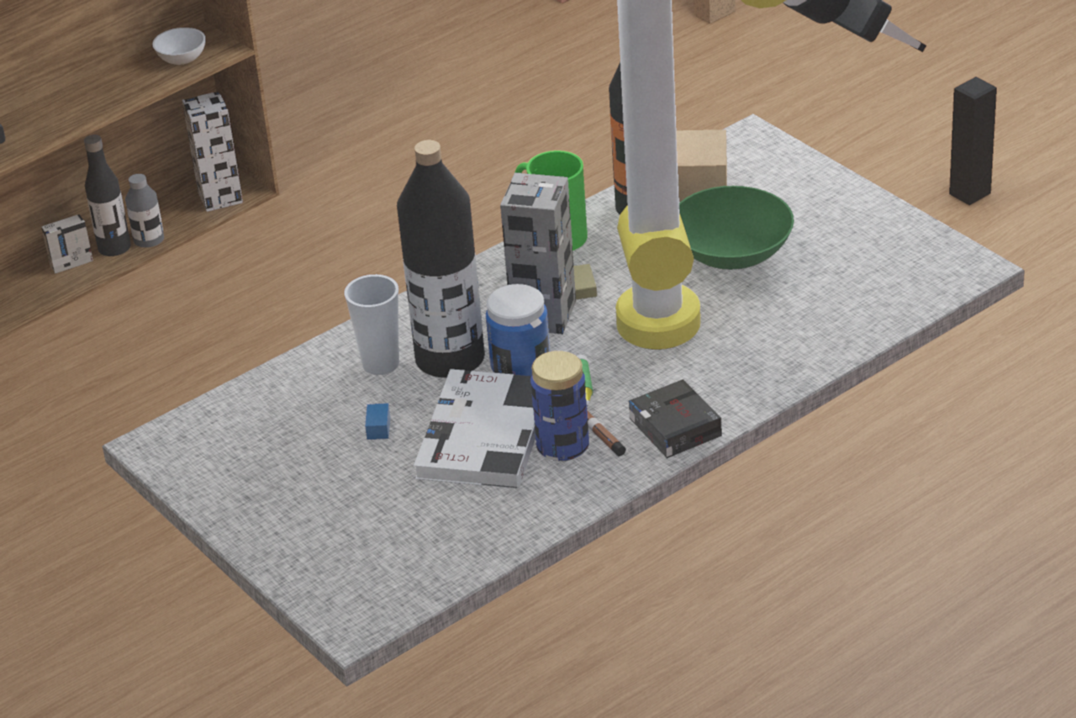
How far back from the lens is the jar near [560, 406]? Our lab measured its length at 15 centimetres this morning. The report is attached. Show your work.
Actual size = 15.0 cm (your figure)
Opposite edges: (555, 351), (564, 460)
Apparent size = sqrt((564 - 555)^2 + (460 - 351)^2) = 109 px
Focal length: about 2530 px
Distance from the camera = focal length * actual size / apparent size = 2530 * 15.0 / 109 = 348.2 cm
